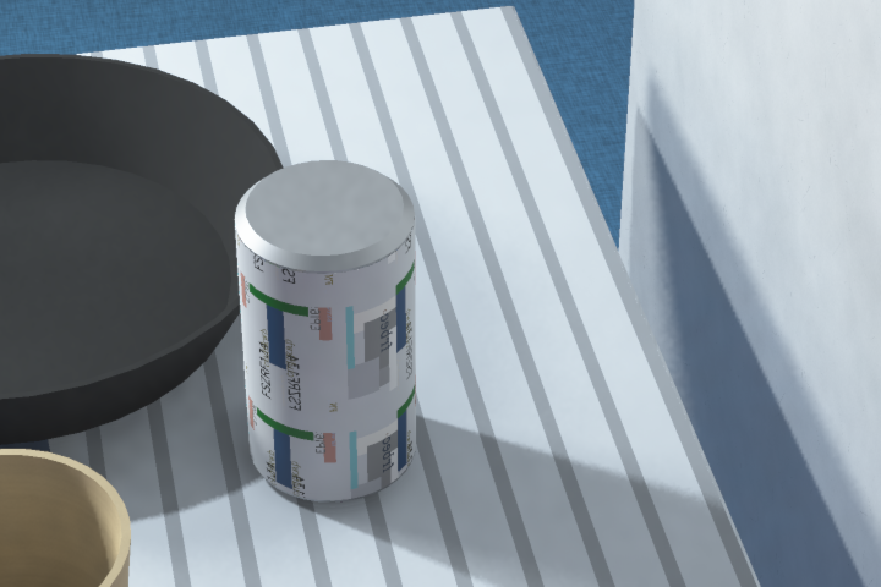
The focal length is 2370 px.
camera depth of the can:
33.8 inches
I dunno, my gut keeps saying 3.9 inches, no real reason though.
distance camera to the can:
33.8 inches
